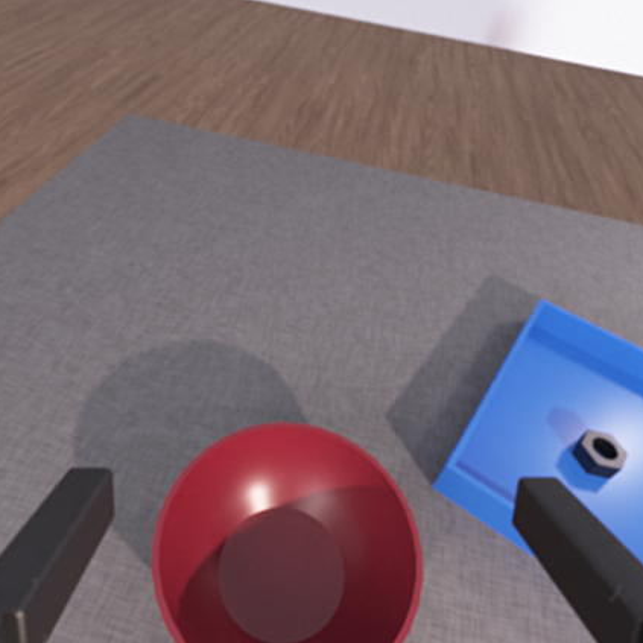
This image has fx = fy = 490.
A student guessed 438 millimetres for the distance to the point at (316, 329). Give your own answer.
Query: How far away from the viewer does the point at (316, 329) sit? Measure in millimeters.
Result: 380 millimetres
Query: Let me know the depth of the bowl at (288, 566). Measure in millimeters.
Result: 254 millimetres
